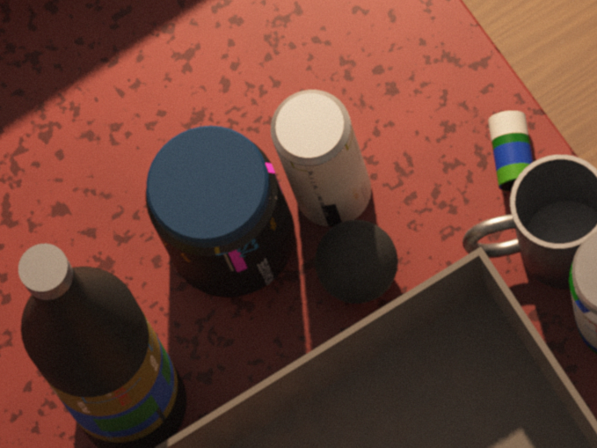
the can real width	5 centimeters
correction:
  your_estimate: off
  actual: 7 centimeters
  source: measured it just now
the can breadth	7 centimeters
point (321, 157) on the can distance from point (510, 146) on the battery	22 centimeters
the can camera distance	287 centimeters
